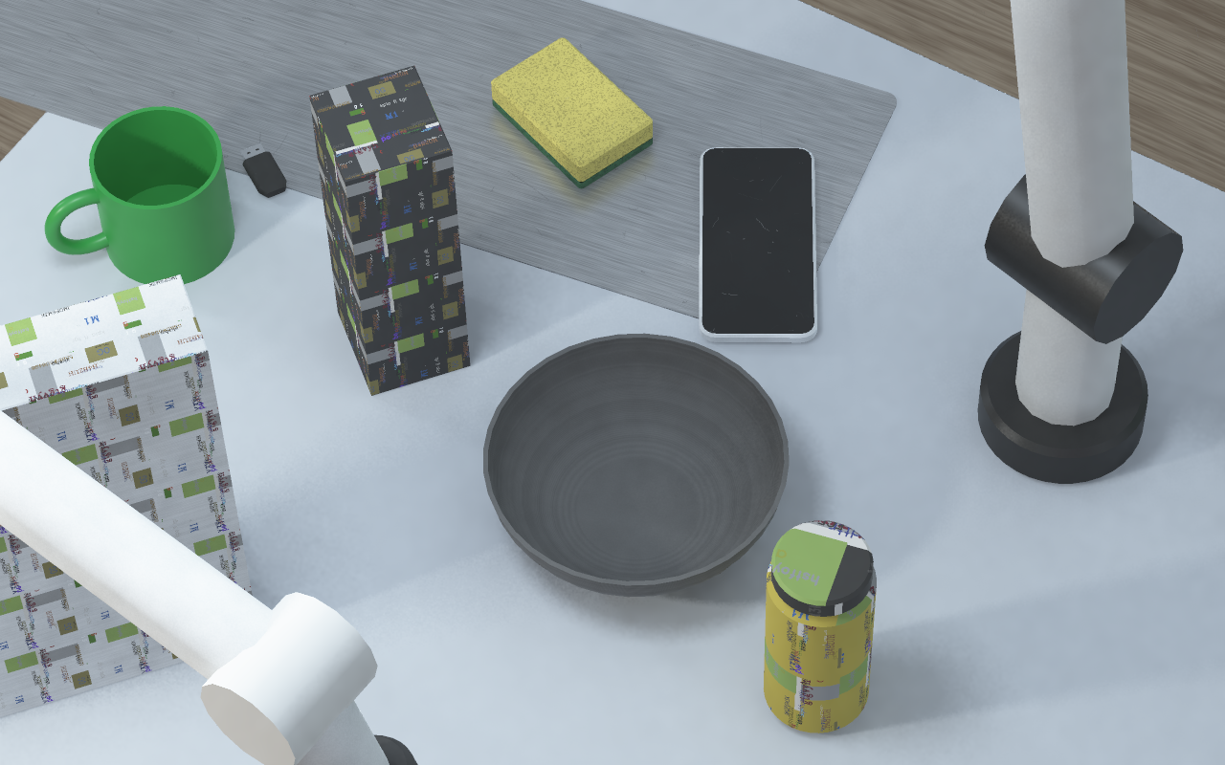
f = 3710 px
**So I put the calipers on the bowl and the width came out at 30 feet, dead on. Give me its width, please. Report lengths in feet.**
It looks closer to 0.6 feet, so I'd double-check that 30 feet.

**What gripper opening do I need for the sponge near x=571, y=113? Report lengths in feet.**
0.2 feet

